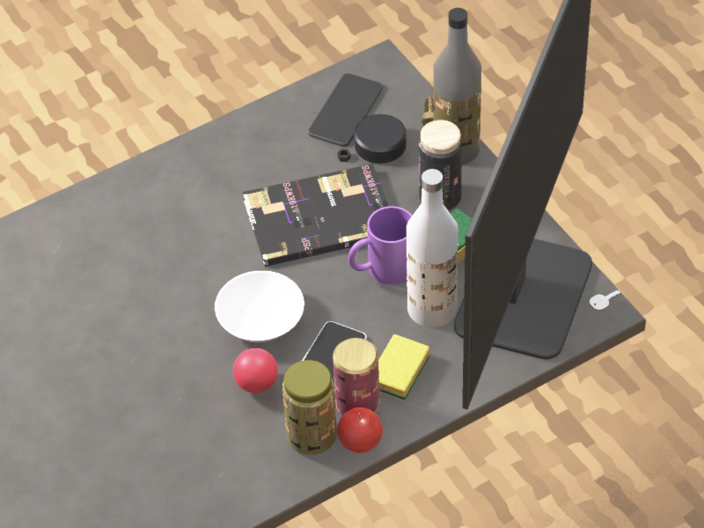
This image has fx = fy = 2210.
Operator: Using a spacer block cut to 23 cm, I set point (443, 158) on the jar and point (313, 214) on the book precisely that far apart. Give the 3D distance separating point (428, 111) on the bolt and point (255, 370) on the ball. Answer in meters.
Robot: 0.61
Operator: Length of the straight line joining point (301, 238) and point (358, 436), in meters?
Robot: 0.41
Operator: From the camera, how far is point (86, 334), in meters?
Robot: 3.32
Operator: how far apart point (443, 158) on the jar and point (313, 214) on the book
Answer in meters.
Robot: 0.23
